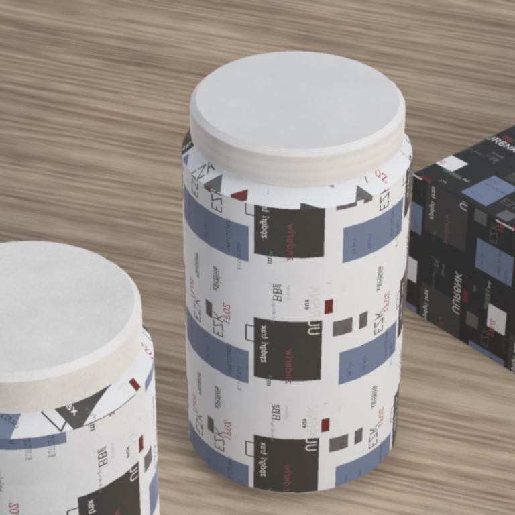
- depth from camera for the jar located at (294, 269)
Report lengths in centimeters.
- 62.5 centimeters
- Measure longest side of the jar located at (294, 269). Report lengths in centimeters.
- 16.1 centimeters
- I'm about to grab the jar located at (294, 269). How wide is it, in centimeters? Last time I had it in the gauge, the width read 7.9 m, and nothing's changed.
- 7.9 m can't be right. It looks like about 7.9 centimeters.
